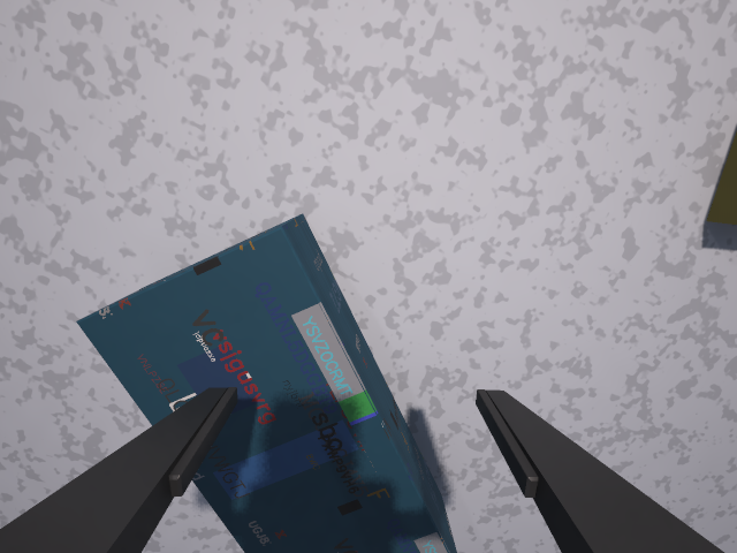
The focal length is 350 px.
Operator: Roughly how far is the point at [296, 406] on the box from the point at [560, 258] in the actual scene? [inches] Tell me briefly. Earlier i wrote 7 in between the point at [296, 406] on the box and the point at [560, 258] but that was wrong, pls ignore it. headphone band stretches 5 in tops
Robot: About 6 in, straight-line.
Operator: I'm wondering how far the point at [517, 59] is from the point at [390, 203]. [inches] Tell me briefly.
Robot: Straight line: 3 in.
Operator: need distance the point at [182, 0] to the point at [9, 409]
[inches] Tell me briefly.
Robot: Around 9 in, point to point.
